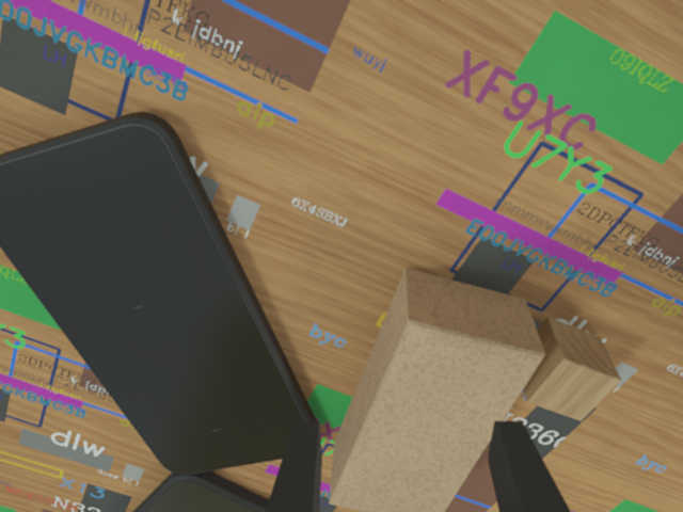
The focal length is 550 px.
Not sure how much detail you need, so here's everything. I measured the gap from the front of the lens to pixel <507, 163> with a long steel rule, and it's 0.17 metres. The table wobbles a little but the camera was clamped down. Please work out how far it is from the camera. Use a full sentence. Measured from the camera, pixel <507, 163> is 0.17 metres away.
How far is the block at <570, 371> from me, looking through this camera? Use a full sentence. The block at <570, 371> has a depth from the camera of 0.184 metres.
